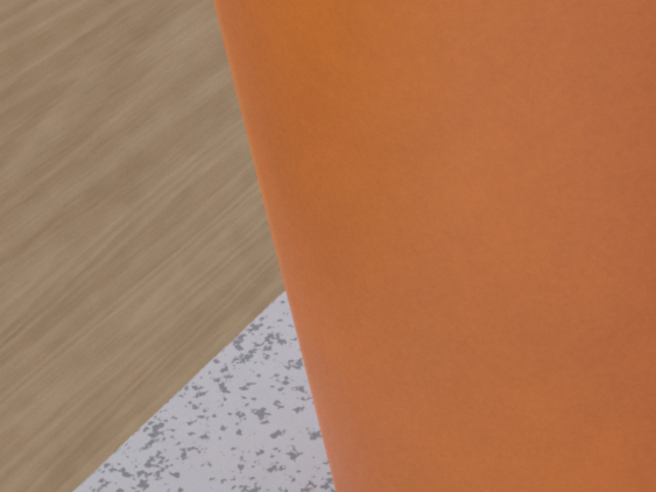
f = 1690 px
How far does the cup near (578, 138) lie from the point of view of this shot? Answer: 6in
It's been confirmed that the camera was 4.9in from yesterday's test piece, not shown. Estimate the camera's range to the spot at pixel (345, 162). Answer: 7in
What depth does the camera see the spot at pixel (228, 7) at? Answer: 7in
